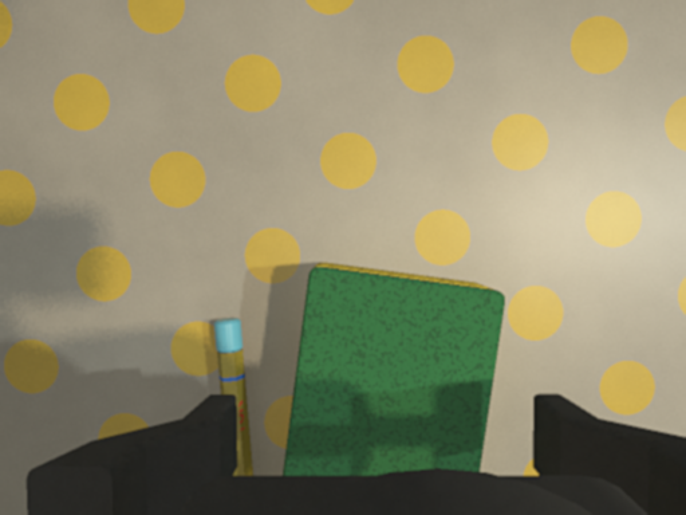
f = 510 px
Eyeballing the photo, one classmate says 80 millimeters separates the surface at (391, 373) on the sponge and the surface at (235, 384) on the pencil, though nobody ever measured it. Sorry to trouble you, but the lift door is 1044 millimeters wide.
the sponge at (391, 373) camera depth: 173 millimeters.
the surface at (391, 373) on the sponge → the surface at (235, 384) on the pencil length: 64 millimeters.
